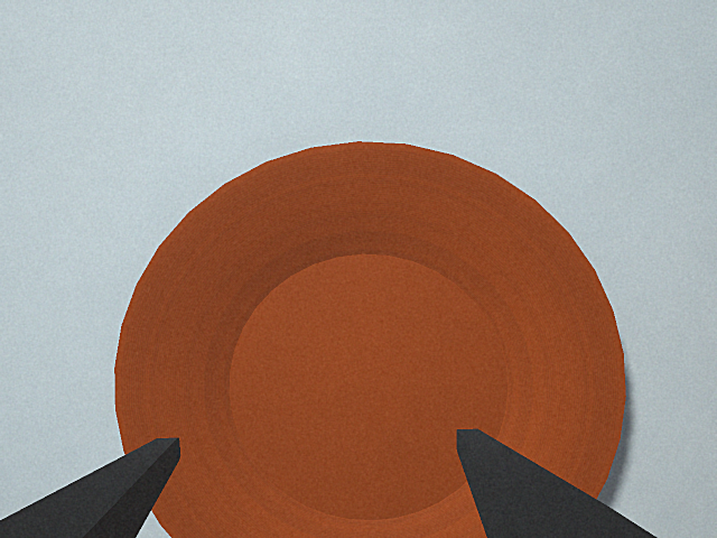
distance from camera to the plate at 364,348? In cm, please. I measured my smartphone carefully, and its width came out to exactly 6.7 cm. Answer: 25.2 cm
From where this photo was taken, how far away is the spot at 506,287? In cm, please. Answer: 24.1 cm
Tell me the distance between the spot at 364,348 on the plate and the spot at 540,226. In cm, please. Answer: 10.1 cm
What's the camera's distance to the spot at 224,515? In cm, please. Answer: 25.7 cm
